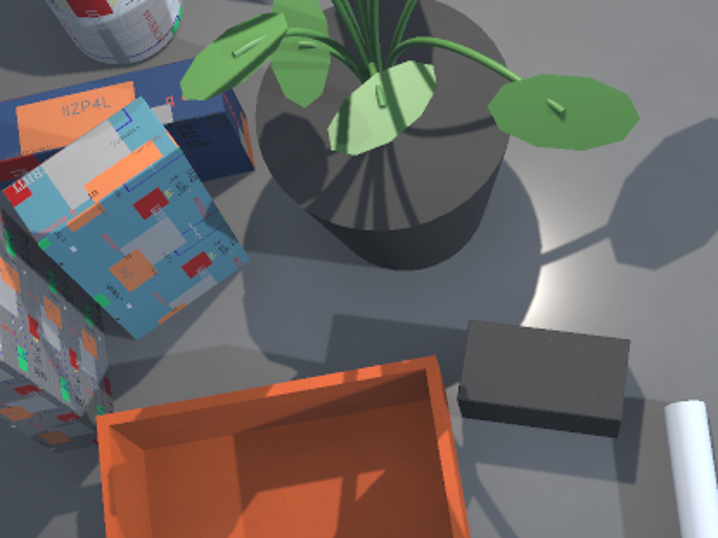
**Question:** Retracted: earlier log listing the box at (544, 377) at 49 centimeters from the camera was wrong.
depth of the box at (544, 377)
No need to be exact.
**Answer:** About 81 centimeters

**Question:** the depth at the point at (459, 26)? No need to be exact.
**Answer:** About 80 centimeters

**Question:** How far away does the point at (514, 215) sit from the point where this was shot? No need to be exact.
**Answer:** About 89 centimeters

